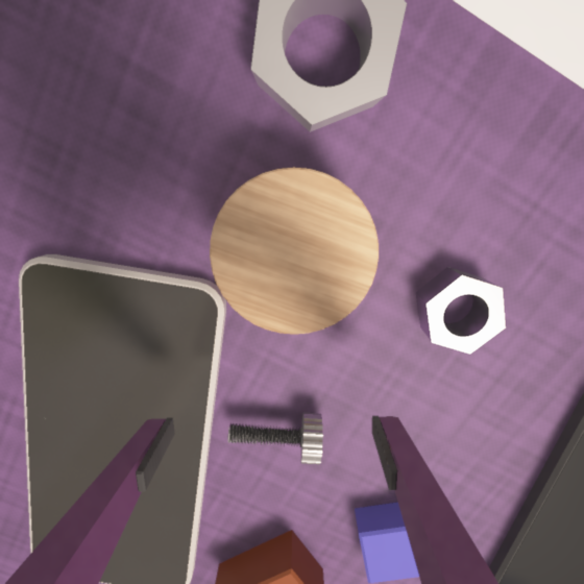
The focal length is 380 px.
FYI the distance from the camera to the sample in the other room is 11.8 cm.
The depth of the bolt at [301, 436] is 15.1 cm.
